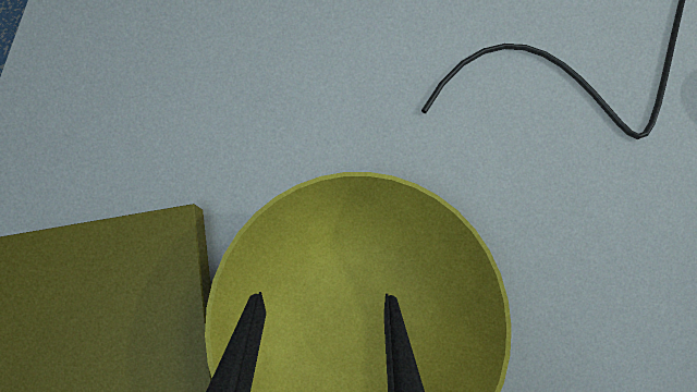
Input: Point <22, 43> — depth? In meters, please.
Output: Roughly 0.33 metres.
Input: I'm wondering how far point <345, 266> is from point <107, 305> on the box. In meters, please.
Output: I'd say 0.16 metres.
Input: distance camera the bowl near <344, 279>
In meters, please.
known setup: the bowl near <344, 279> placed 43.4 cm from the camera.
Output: From what you told me, 0.434 metres.
